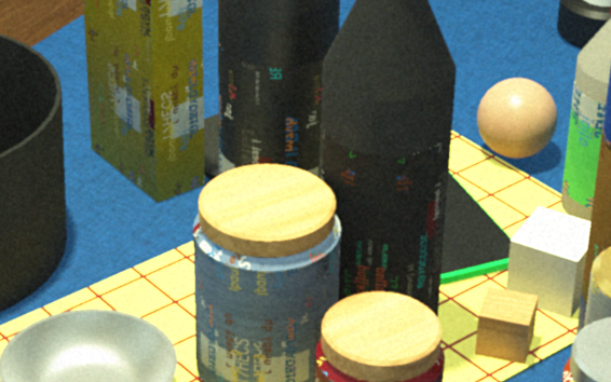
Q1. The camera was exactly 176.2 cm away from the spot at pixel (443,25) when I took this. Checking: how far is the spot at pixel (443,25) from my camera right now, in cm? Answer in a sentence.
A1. No need to estimate: it's 176.2 cm.

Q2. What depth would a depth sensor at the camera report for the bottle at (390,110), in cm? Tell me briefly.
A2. 119.7 cm from the camera.

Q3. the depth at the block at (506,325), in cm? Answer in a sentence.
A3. The depth is 130.3 cm.

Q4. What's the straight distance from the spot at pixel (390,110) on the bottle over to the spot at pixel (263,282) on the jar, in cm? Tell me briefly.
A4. Straight line: 14.2 cm.

